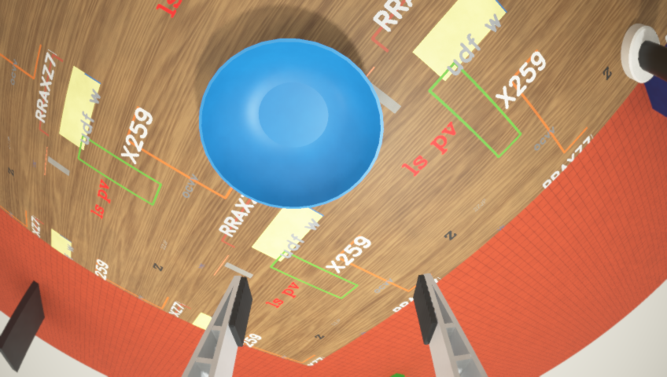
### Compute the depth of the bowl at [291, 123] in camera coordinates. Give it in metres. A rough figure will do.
0.36 meters

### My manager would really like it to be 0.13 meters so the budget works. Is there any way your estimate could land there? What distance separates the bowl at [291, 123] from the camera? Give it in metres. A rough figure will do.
0.36 meters

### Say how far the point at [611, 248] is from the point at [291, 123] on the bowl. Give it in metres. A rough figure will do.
2.62 meters

